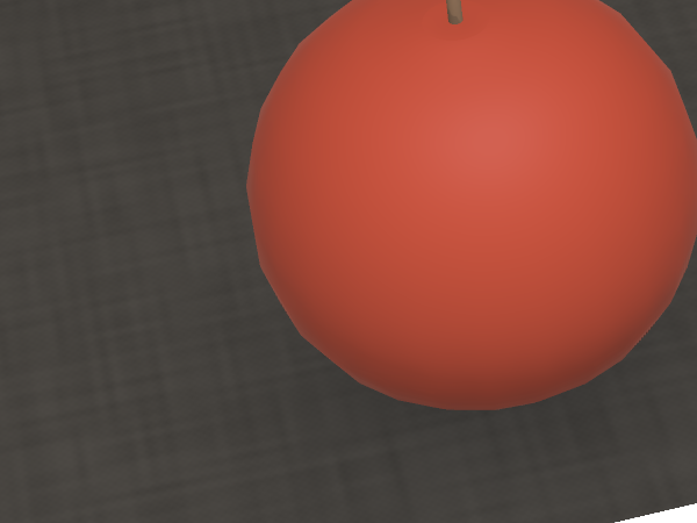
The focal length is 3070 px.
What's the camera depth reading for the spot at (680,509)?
About 48.1 cm.
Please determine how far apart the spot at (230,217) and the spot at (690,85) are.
About 9.8 cm.
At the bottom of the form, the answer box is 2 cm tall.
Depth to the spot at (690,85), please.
About 62.3 cm.
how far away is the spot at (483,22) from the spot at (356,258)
About 4.6 cm.
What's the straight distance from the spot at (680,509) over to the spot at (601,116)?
About 7.3 cm.
